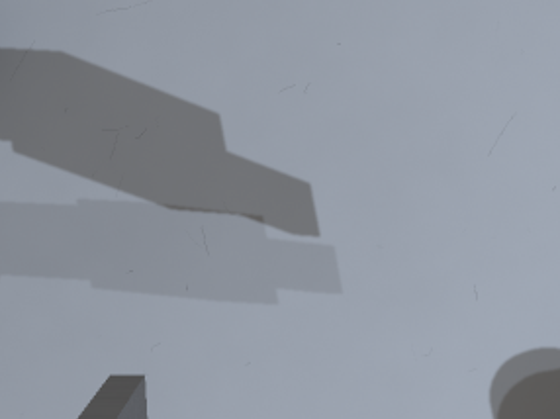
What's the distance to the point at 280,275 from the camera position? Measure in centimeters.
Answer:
approximately 24 cm
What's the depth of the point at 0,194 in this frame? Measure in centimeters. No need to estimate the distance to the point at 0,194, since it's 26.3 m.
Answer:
26.3 m can't be right. It looks like about 26.3 cm.
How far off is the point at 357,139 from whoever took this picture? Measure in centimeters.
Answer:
approximately 23.7 cm
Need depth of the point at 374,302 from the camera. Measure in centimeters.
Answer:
approximately 23.3 cm
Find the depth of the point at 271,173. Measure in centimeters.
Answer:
approximately 24.2 cm
